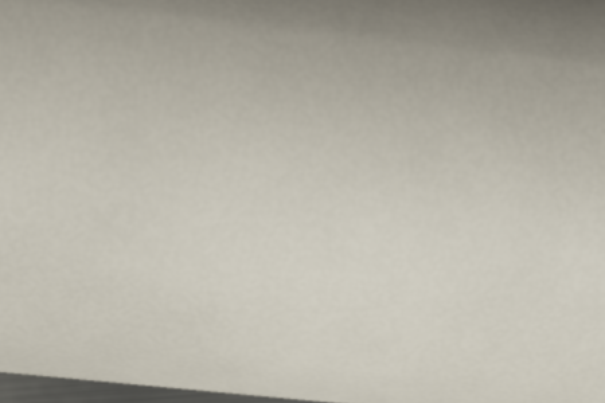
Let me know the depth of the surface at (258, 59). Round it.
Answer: ~22cm.
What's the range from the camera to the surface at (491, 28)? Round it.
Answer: ~23cm.
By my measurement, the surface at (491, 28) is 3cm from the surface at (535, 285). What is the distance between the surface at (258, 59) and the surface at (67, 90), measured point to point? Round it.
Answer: ~2cm.
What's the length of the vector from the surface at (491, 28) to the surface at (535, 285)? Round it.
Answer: 3cm.
